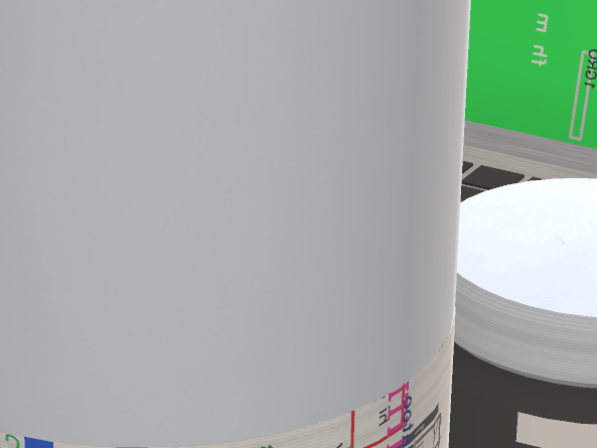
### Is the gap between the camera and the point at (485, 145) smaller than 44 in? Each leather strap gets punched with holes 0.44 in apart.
Yes

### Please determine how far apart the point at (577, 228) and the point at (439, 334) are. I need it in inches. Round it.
5

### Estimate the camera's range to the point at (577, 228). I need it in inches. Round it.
17

